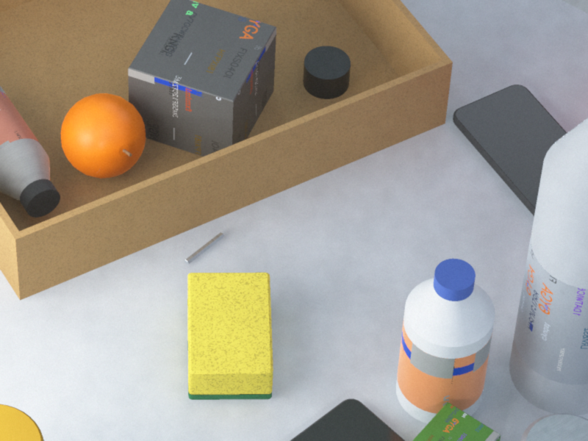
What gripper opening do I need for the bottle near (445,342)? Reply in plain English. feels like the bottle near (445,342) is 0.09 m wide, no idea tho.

Around 0.07 m across.

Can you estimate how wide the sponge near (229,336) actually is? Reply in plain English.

Close to 0.06 m.

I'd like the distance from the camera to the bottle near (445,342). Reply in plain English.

It's about 1.83 m away.

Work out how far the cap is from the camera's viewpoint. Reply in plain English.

Roughly 2.11 m.

